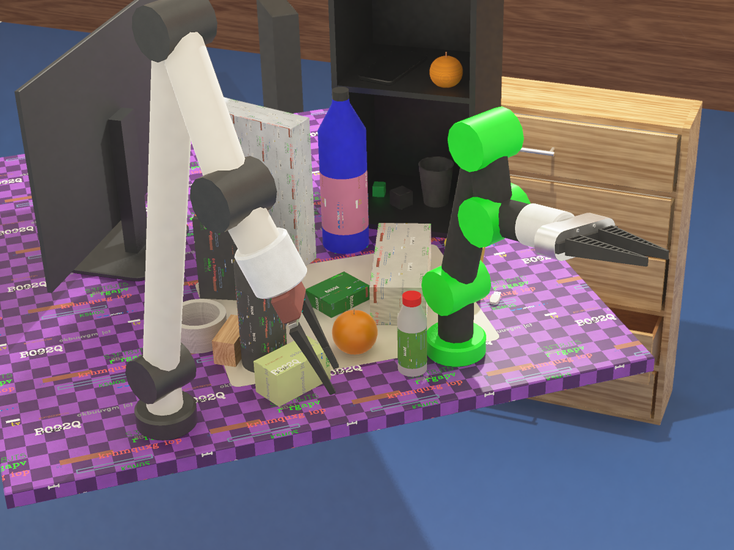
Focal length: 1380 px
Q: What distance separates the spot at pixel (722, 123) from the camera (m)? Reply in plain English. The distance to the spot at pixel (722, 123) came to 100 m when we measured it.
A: It looks closer to 5.3 m, so I'd double-check that 100 m.
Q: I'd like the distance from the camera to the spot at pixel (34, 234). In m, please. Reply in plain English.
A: Close to 2.67 m.
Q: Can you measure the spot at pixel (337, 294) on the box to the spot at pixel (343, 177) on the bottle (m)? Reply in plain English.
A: They're about 0.23 m apart.
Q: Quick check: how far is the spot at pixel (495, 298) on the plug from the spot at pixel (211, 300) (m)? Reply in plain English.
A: ~0.49 m
